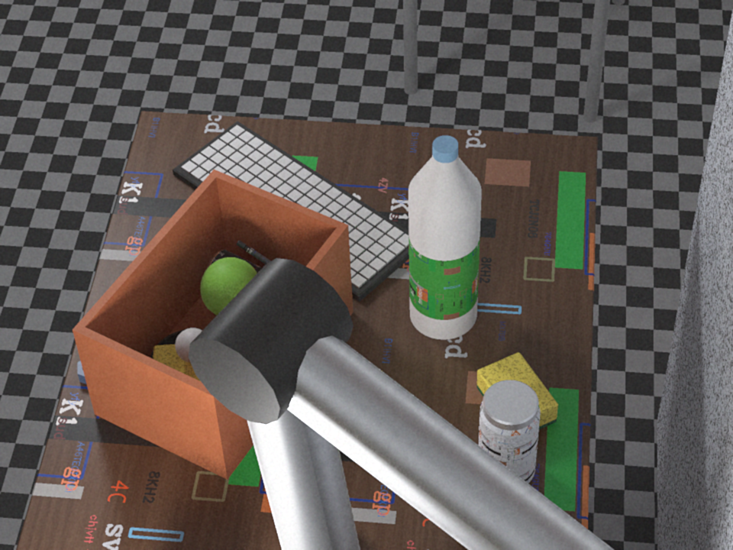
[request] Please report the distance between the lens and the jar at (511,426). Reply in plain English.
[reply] Relative to the camera, the jar at (511,426) sits at a depth of 186 centimeters.
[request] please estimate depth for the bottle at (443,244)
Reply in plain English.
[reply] The distance from the camera to the bottle at (443,244) is 197 centimeters.
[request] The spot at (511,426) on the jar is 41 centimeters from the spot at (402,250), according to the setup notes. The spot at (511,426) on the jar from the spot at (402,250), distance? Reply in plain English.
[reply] In the real scene, the spot at (511,426) on the jar and the spot at (402,250) are separated by 41 centimeters, point to point.
